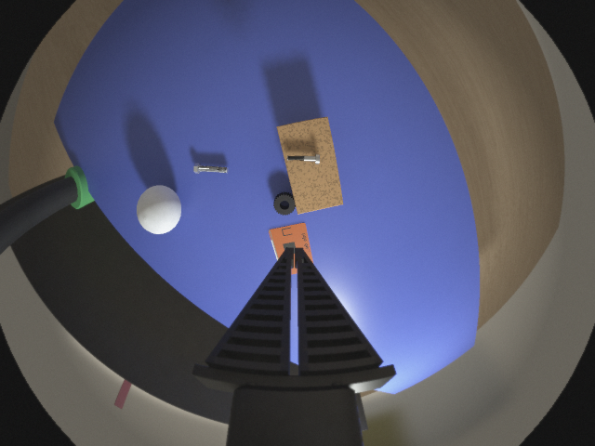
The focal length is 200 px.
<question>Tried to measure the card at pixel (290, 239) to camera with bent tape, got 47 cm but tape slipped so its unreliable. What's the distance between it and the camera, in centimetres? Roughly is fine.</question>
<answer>28 cm</answer>
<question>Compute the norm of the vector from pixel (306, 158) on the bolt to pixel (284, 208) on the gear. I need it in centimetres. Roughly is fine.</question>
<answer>8 cm</answer>
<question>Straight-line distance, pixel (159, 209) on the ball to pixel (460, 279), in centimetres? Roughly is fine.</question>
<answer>62 cm</answer>
